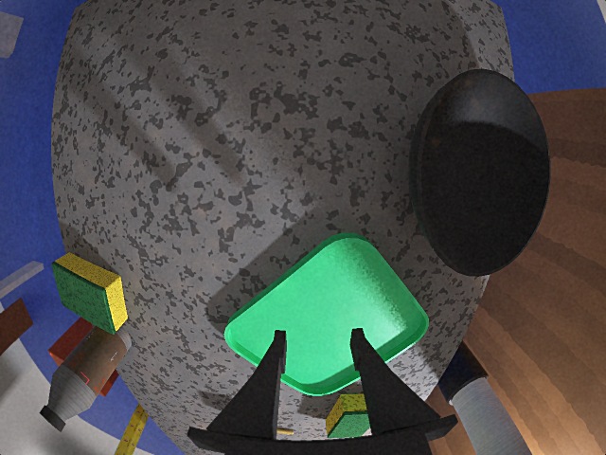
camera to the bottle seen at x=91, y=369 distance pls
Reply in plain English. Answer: The distance between the lens and the bottle seen at x=91, y=369 is 149mm.
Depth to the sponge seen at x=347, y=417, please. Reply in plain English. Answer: The depth of the sponge seen at x=347, y=417 is 233mm.
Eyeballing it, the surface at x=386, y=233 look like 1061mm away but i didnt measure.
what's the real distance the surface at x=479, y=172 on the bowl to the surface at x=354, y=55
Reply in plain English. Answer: A straight line from the surface at x=479, y=172 on the bowl to the surface at x=354, y=55 would be 155mm long.
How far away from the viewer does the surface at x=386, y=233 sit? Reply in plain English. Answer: Along the camera's viewing axis, the surface at x=386, y=233 is 196mm out.
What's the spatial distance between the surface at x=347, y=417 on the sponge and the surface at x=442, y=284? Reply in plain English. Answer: The straight-line distance between the surface at x=347, y=417 on the sponge and the surface at x=442, y=284 is 208mm.
